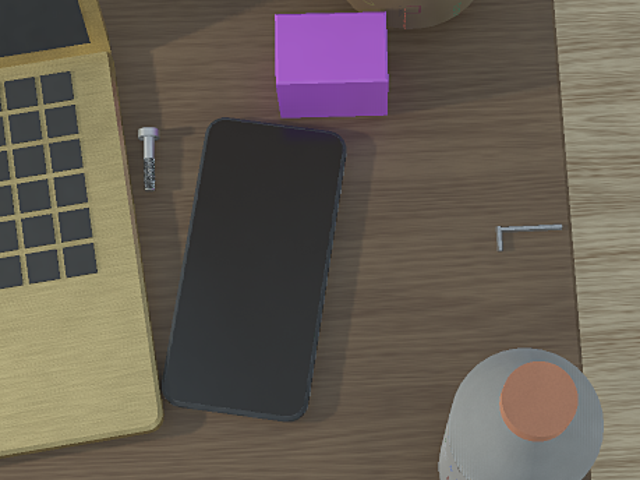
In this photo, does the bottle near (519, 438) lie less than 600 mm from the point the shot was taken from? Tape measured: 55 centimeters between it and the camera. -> yes
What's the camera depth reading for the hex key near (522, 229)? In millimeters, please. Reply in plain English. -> The range from the camera to the hex key near (522, 229) is 708 mm.
